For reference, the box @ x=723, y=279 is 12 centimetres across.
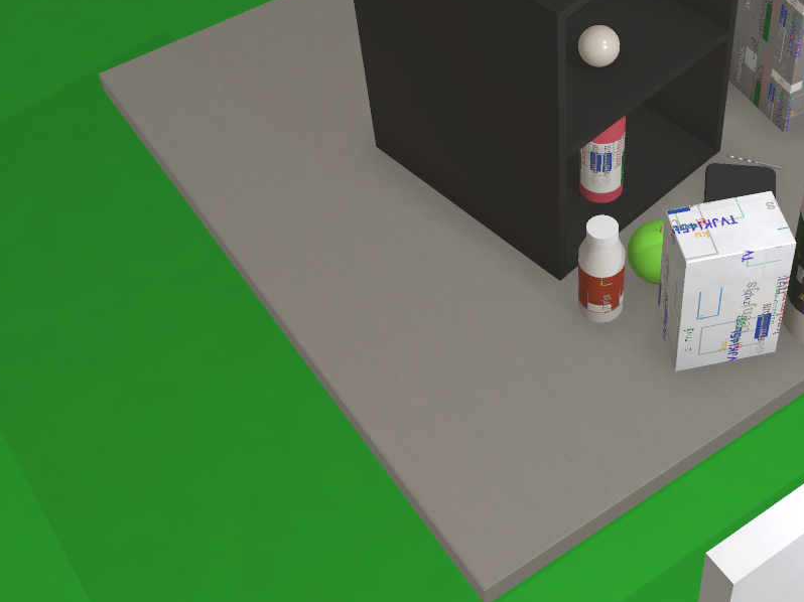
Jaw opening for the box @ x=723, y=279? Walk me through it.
Actual span ~ 12.0 cm, as given
So the width is 12.0 cm.
